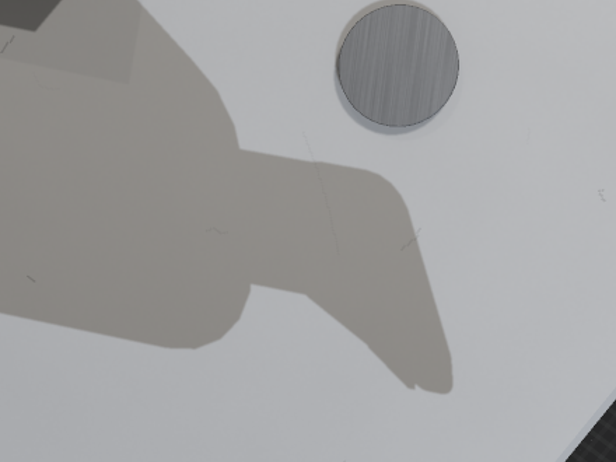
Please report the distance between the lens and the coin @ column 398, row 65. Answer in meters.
Roughly 0.17 m.
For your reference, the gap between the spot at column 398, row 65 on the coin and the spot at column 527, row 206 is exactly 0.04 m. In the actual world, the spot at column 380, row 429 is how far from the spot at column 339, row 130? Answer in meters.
Roughly 0.07 m.
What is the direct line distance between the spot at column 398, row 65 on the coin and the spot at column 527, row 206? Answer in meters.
0.04 m.
